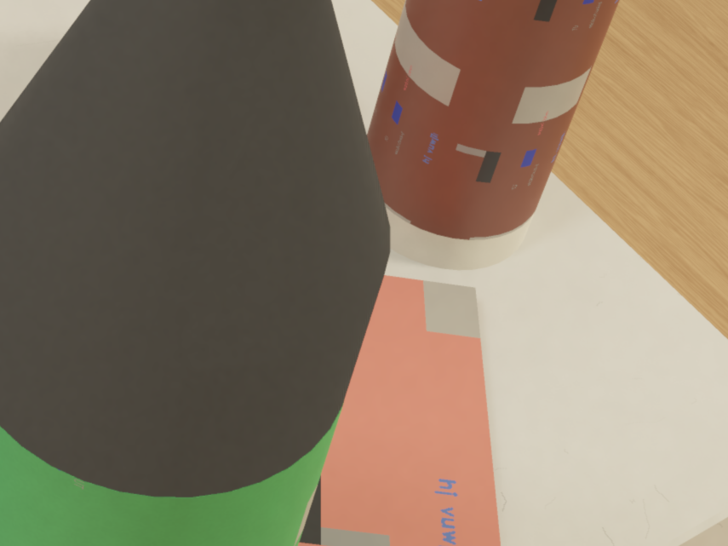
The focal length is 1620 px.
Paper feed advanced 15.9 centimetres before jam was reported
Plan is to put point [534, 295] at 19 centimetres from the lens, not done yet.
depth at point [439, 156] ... 53.3 centimetres
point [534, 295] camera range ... 56.7 centimetres
